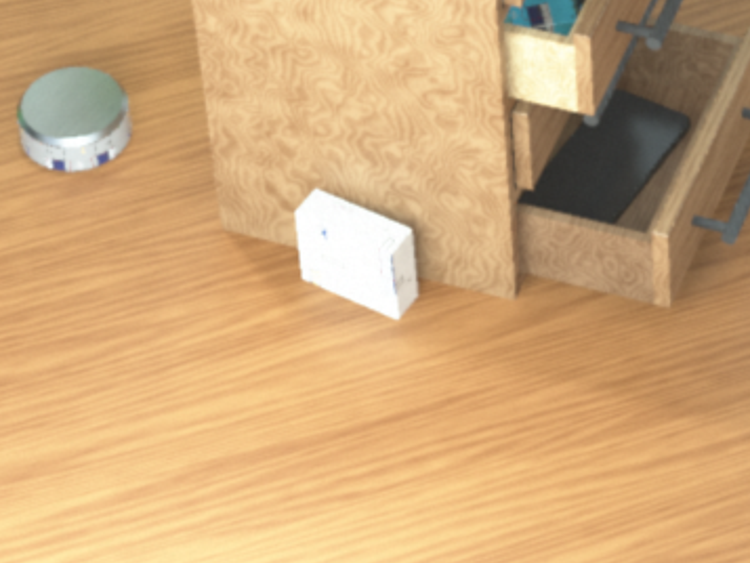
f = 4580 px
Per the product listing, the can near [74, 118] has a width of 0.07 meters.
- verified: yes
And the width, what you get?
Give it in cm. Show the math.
True size ≈ 7.0 cm (your figure)
There's nothing to calculate: the width is 7.0 cm.
